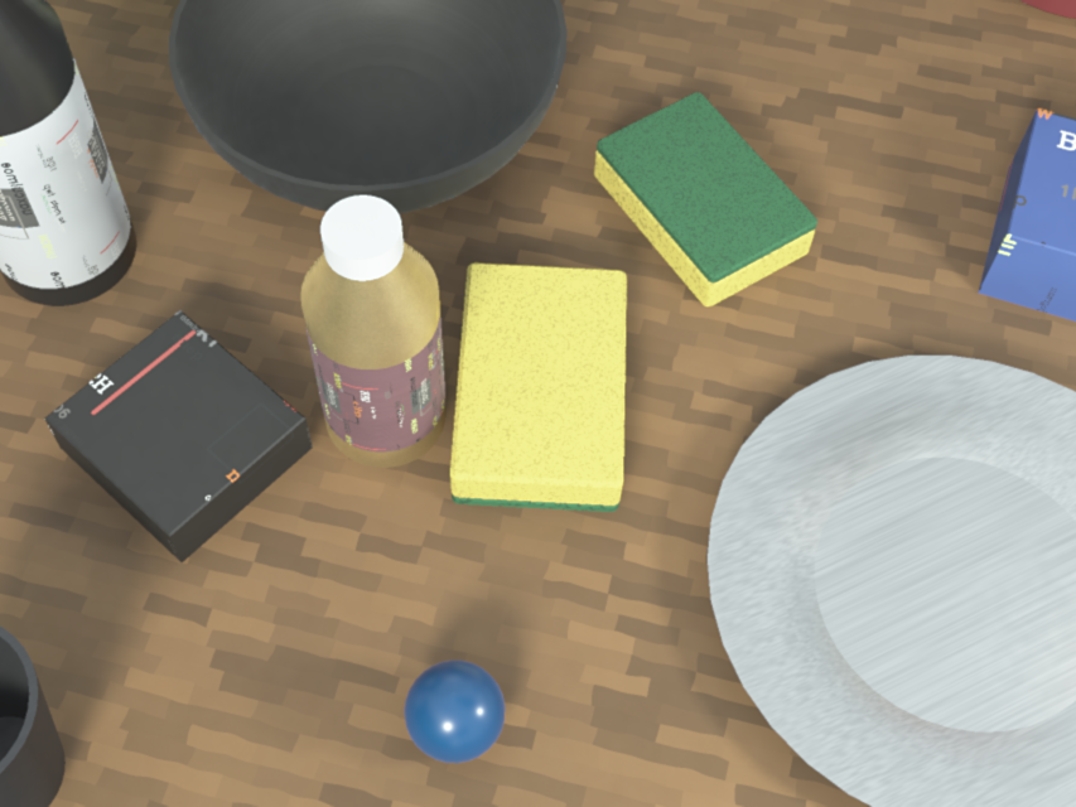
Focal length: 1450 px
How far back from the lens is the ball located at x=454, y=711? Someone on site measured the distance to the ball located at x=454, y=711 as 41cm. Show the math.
Depth = 41.0 cm (your figure)
No estimate is needed, so the answer is 41.0 cm.
